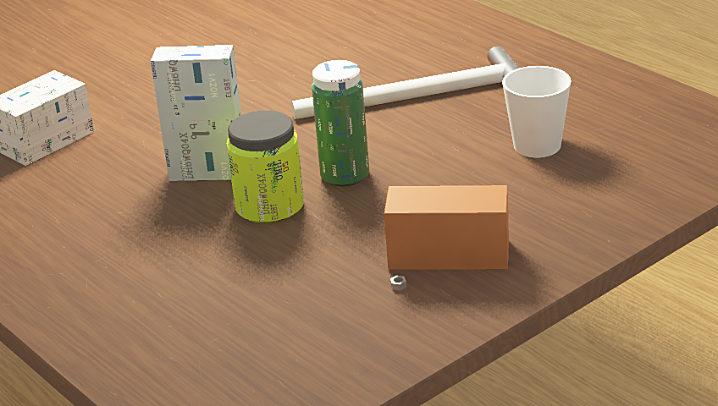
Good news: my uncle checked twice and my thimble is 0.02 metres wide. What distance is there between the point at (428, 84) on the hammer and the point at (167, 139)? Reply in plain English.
Close to 0.38 metres.
